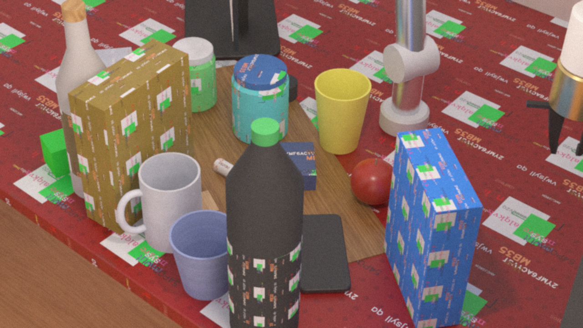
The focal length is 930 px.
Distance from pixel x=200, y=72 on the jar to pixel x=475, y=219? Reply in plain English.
The distance is about 57 cm.

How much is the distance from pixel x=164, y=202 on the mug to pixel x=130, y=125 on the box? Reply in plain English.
The distance is about 10.9 cm.

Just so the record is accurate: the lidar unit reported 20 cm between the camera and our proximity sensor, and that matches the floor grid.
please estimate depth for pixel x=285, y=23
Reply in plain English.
Looks like 174.1 cm.

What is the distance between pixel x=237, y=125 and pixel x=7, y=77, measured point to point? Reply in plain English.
Around 43.5 cm.

